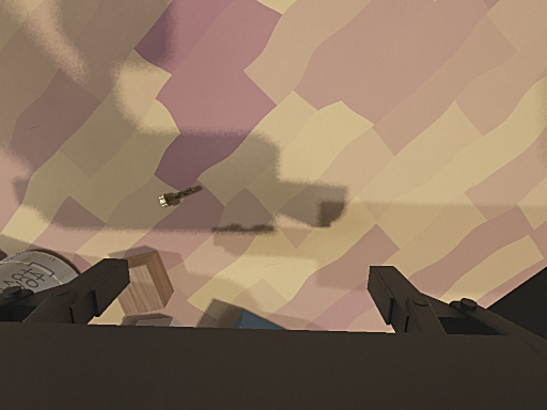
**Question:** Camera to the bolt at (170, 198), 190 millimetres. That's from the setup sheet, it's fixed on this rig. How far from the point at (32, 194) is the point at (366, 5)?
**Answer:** I get 230 millimetres.

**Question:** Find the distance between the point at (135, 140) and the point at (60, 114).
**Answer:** I get 45 millimetres.

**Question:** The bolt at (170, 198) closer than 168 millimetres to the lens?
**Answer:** no

